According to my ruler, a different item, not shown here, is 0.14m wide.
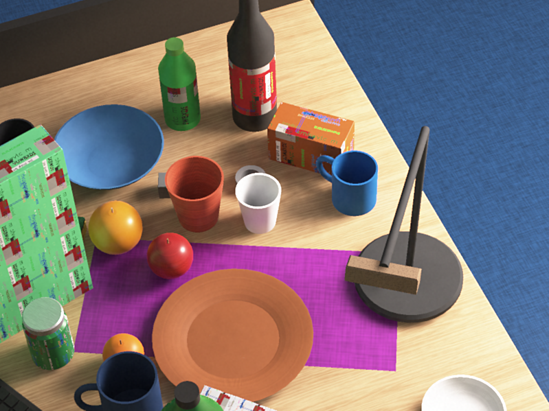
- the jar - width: 0.06m
